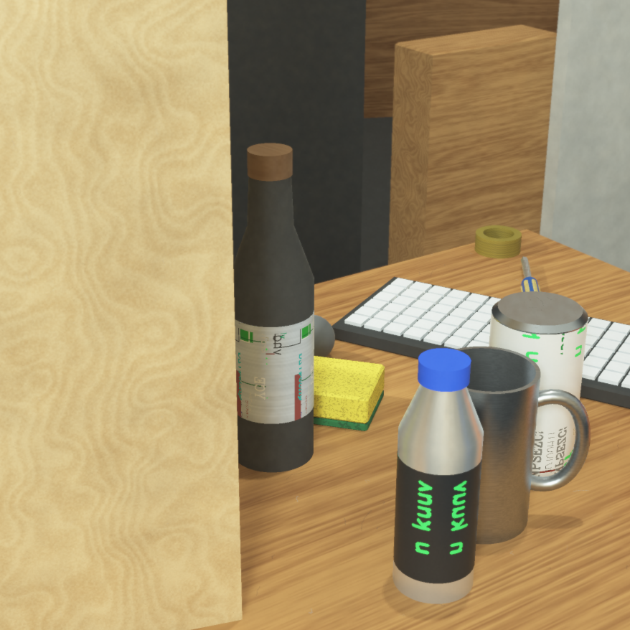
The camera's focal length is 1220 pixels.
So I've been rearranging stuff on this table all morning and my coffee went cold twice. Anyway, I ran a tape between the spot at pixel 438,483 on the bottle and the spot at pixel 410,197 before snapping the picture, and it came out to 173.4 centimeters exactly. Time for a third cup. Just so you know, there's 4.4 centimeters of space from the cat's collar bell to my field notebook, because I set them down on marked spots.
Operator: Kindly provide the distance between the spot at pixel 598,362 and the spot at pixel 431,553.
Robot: 35.2 centimeters
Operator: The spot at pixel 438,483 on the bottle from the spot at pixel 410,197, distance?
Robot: 173.4 centimeters
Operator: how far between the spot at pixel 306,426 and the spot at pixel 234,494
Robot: 20 centimeters
